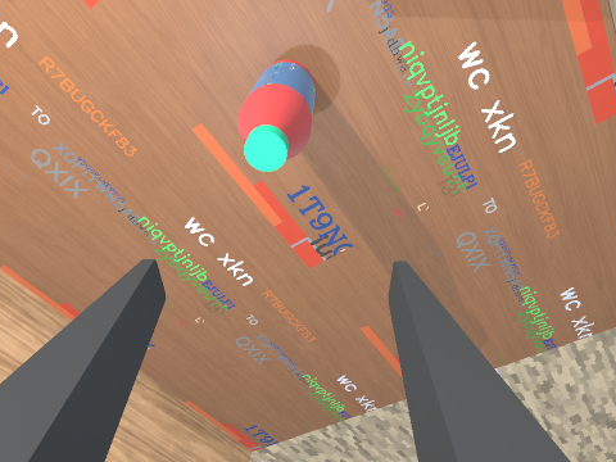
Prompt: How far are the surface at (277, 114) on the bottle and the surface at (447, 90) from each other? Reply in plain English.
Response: ~8.6in

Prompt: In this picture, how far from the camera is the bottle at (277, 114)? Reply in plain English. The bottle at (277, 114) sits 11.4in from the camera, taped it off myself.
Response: According to the information above, 11.4in.

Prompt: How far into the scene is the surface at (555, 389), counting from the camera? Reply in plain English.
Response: The depth is 77.1in.

